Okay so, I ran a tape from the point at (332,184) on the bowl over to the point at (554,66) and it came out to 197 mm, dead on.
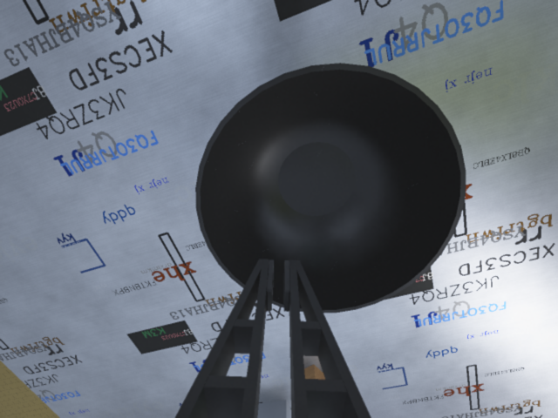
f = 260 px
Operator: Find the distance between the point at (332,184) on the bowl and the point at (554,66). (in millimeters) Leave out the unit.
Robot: 197
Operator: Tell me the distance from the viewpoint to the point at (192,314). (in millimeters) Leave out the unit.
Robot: 331
